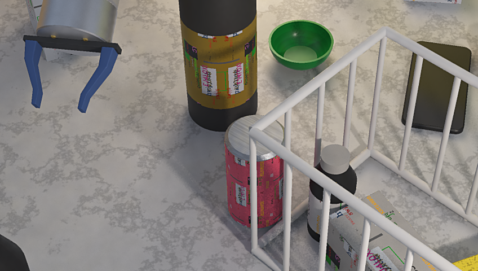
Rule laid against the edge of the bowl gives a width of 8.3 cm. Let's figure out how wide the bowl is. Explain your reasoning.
True size = 8.3 cm (given)
There's nothing to calculate: the width is 8.3 cm.
